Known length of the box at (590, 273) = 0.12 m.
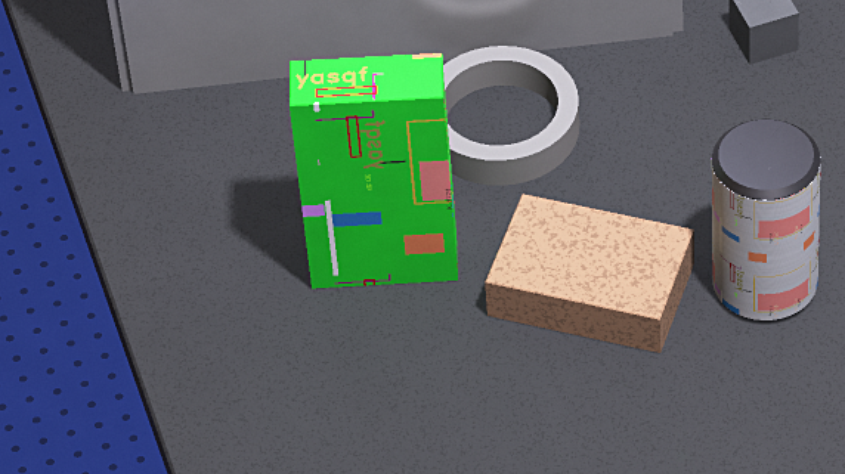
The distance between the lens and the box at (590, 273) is 2.49 m.
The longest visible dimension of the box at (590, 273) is 0.12 m.
